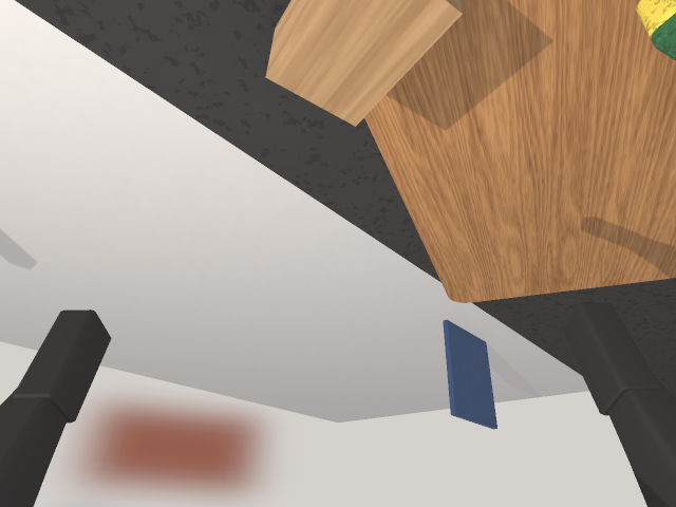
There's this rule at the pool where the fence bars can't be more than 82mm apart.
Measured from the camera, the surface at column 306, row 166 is 257mm away.
